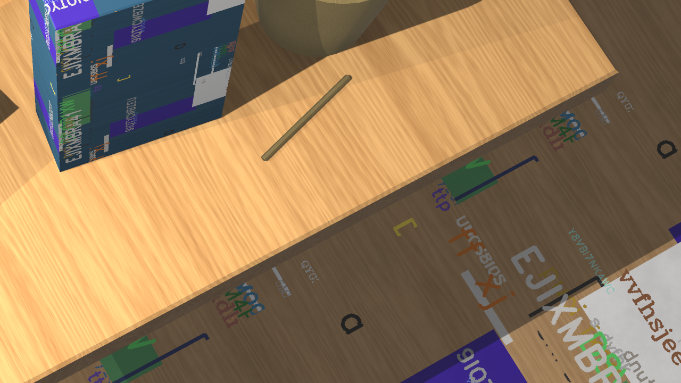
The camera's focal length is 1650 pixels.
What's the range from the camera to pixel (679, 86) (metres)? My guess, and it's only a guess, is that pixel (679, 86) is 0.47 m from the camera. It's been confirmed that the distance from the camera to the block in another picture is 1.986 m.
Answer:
1.638 m
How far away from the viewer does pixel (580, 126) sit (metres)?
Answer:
1.607 m
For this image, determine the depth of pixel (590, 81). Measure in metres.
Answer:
0.93 m
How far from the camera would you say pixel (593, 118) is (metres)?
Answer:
1.612 m
